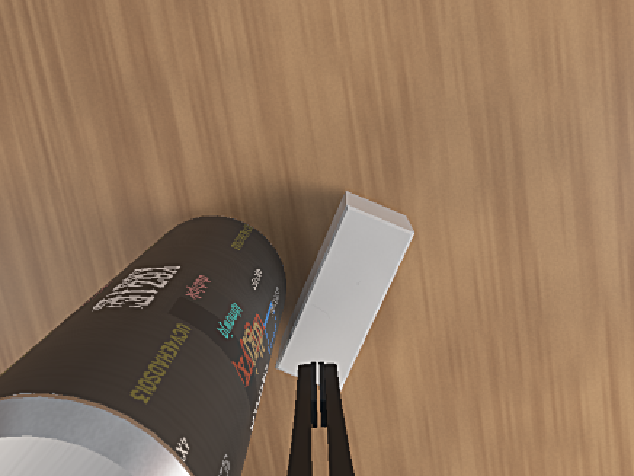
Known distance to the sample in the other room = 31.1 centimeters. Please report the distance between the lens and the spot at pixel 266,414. Close to 23.6 centimeters.
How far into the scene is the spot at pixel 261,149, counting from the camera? Depth: 20.9 centimeters.
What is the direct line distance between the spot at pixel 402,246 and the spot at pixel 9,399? 12.5 centimeters
